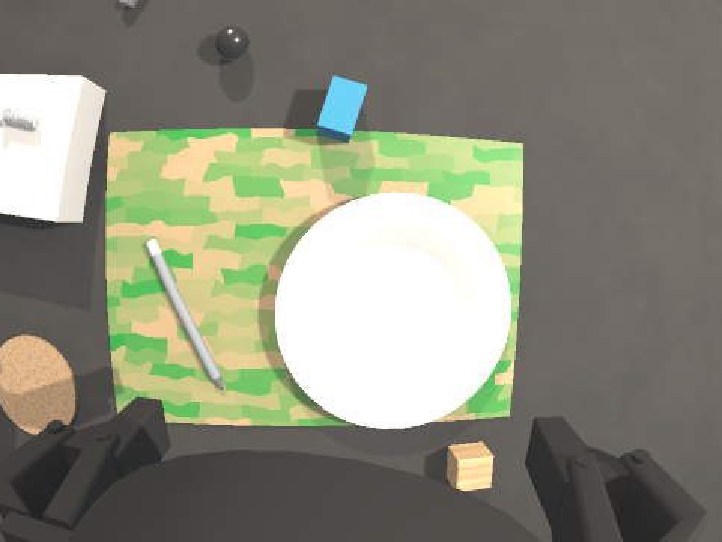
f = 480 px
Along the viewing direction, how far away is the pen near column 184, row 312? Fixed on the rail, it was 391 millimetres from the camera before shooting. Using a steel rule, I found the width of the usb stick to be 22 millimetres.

391 millimetres

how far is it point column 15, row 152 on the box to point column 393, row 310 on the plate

about 358 millimetres

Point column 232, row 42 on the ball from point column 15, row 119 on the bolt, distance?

about 195 millimetres

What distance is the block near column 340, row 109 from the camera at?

about 362 millimetres

